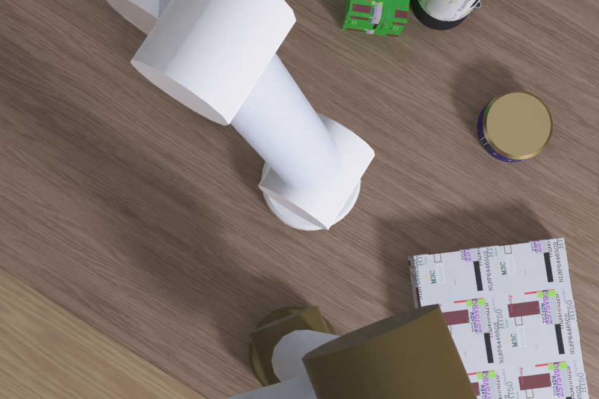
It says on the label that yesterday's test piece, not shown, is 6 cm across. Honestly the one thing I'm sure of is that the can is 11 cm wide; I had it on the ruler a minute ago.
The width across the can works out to 11 cm.
